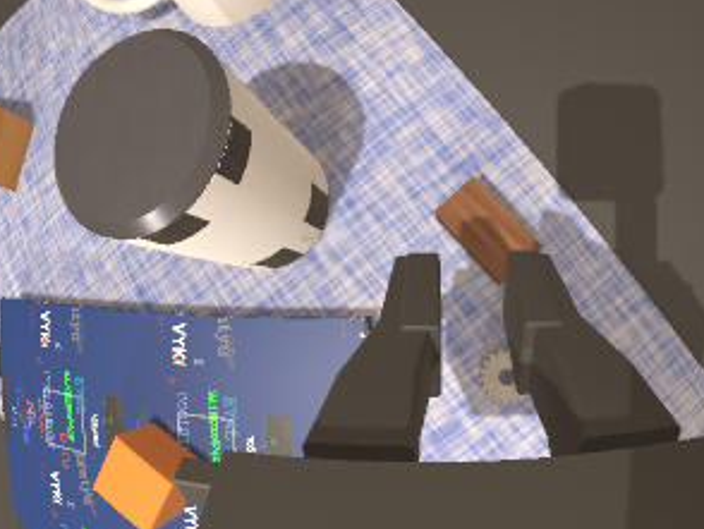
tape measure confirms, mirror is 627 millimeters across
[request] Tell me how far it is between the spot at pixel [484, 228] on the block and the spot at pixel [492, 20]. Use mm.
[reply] 118 millimeters.
